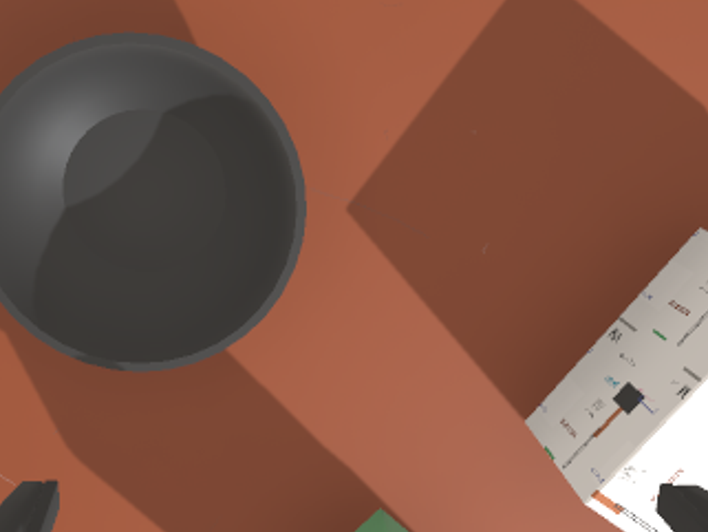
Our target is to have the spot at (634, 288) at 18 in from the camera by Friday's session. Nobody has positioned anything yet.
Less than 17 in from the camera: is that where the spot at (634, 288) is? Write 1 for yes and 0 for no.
1

